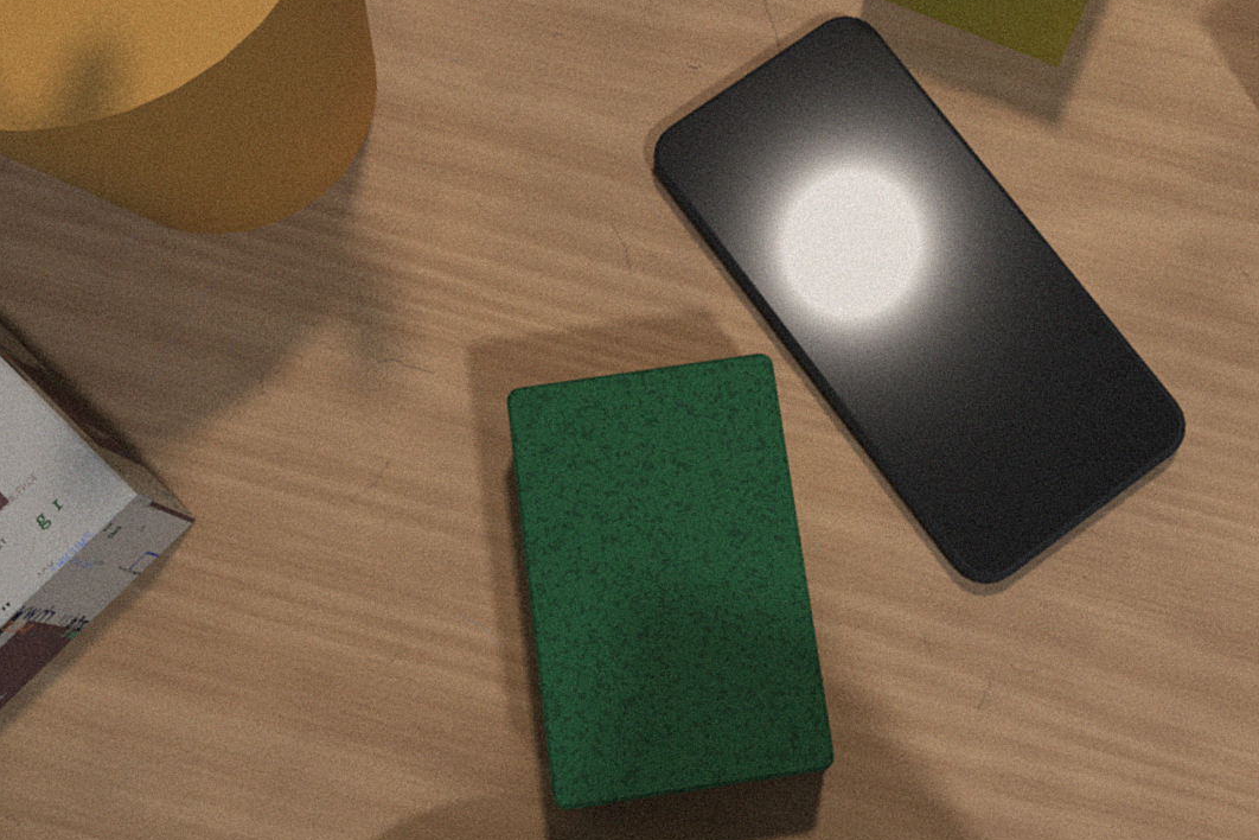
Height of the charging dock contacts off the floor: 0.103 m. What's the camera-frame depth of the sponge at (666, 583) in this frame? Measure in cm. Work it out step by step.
Actual span ≈ 9.7 cm
Edge pixels: (633, 371), (695, 789)
Apparent span = √((695 − 633)² + (789 − 371)²) = 423 px
Focal length ≈ 1460 px
Distance from the camera = focal length × actual span ÷ apparent span = 1460 × 9.7 ÷ 423 = 33.5 cm
